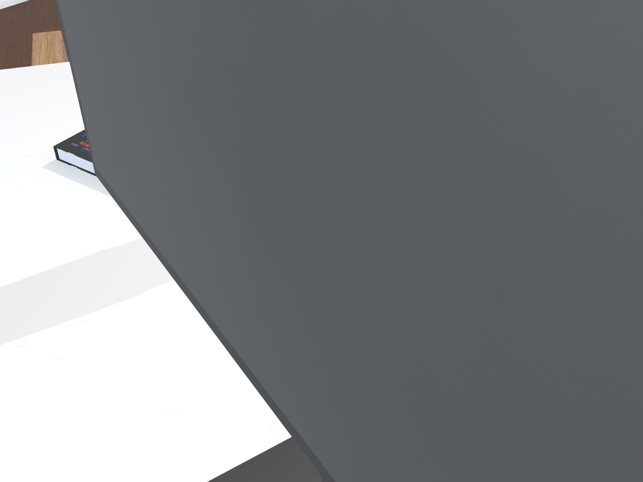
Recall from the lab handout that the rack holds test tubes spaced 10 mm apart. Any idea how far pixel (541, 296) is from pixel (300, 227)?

Roughly 107 mm.

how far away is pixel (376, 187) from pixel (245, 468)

~300 mm

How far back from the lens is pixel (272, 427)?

Roughly 478 mm.

